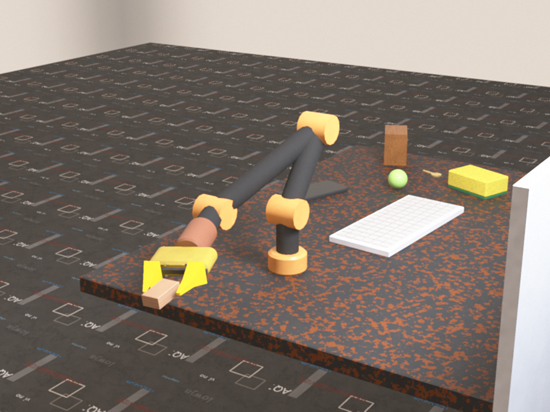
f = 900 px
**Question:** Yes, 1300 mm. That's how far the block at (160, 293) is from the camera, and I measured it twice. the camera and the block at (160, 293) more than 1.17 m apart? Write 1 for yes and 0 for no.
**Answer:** 1

